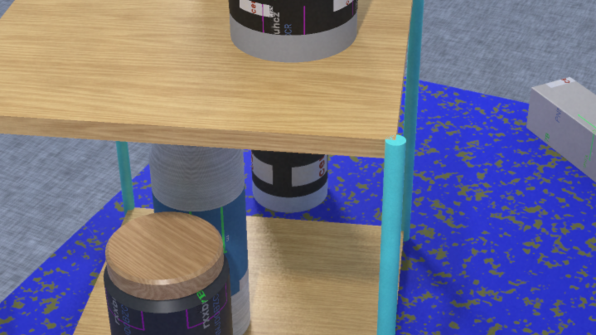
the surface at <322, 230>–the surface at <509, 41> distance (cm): 207.7
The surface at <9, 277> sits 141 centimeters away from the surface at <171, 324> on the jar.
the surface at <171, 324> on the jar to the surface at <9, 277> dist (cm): 141
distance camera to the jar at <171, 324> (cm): 57.6
